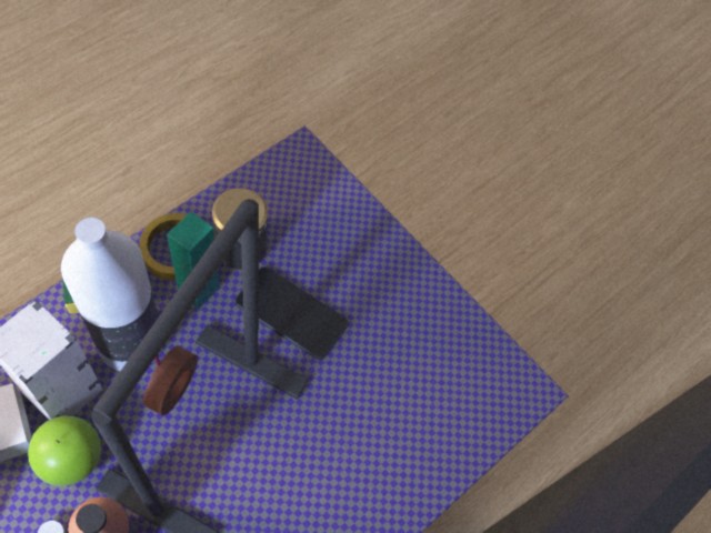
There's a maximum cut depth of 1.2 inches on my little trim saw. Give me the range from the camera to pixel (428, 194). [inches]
87 inches
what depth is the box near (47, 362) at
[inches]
36.4 inches
